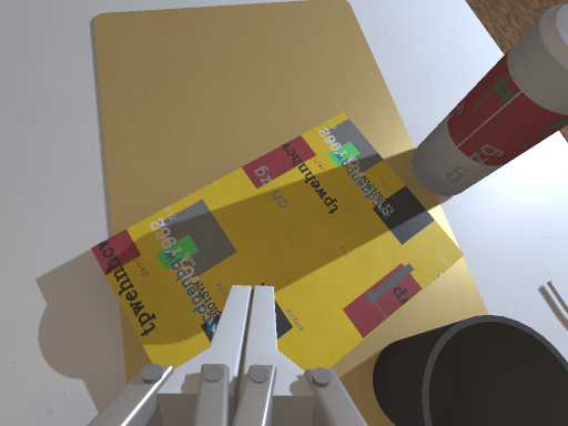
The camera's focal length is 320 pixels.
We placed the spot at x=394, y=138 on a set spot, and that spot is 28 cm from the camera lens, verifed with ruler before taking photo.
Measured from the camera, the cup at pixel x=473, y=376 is 19 cm away.
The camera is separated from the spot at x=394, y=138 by 28 cm.
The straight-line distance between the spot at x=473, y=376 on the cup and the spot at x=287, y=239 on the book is 14 cm.
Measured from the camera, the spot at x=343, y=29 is 32 cm away.
